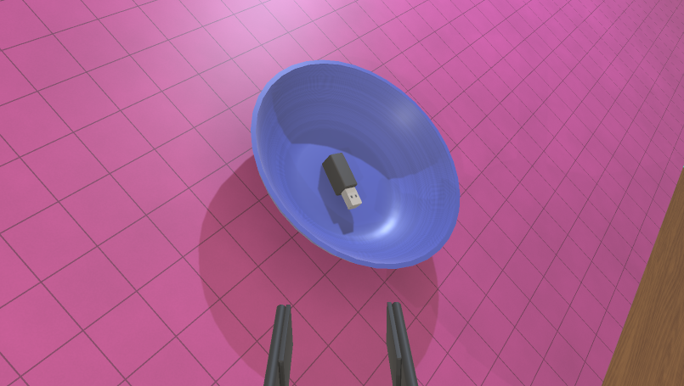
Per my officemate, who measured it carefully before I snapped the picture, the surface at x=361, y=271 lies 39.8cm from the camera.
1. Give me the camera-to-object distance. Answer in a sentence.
The distance between the lens and the surface at x=361, y=271 is 39.8cm.
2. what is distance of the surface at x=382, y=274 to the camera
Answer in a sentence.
The depth of the surface at x=382, y=274 is 40.6cm.
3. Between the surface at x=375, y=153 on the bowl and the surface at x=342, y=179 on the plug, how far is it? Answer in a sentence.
A straight line from the surface at x=342, y=179 on the plug to the surface at x=375, y=153 on the bowl would be 6.2cm long.
